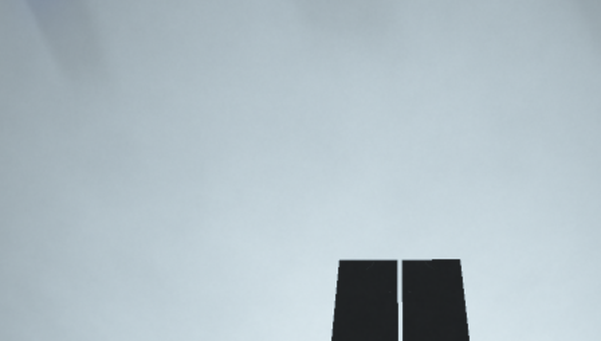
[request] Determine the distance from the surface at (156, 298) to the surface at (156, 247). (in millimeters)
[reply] 32 mm or so.
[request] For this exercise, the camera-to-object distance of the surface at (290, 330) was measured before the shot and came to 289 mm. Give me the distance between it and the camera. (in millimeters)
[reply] That's 289 mm.
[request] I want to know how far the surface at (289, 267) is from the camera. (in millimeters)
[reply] Depth: 269 mm.
